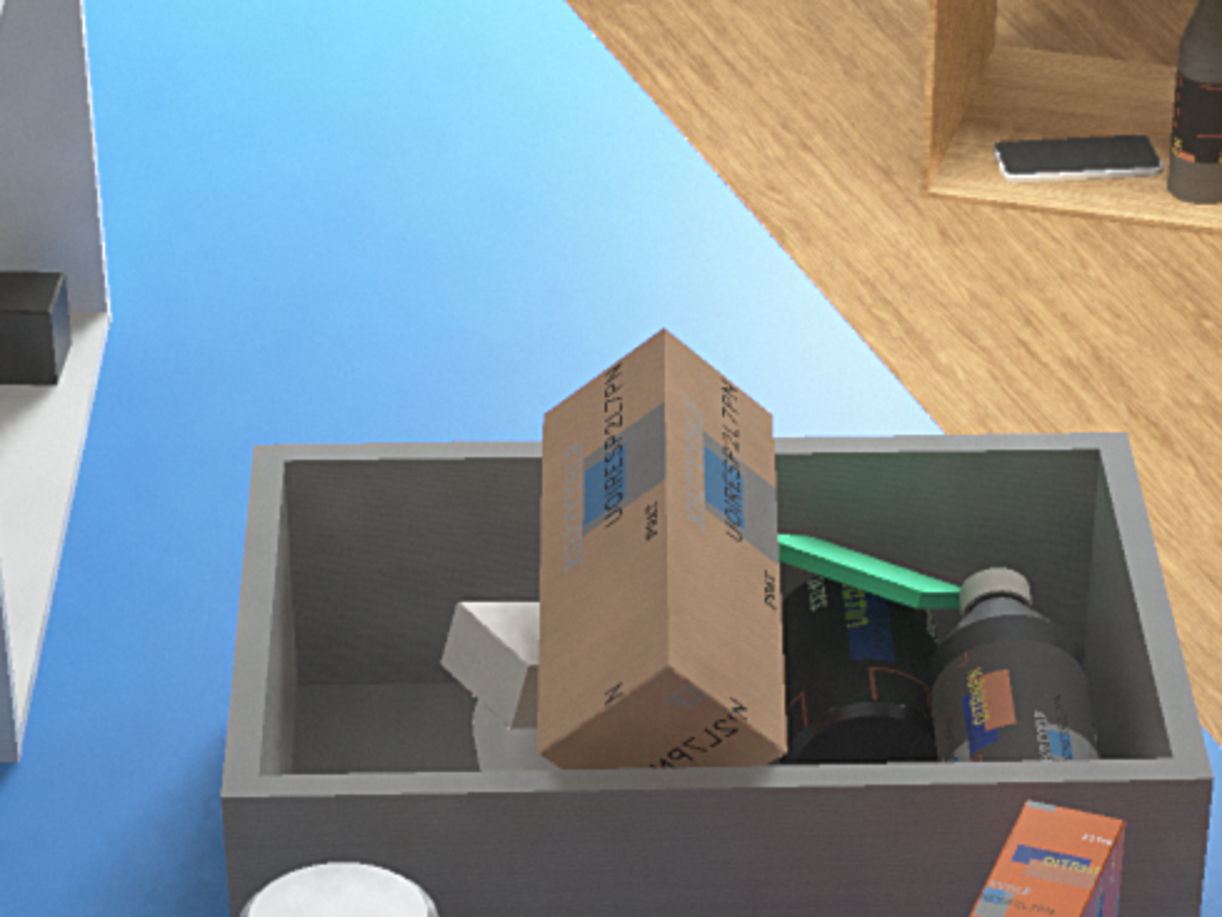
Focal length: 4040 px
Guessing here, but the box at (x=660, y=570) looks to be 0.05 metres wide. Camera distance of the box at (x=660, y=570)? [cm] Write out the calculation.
True span ≈ 9.6 cm
Edges: (541, 548), (778, 548)
Apparent span = 778 - 541 = 237 px
Distance = focal length × true span / apparent span = 4040 × 9.6 / 237 = 163.6 cm
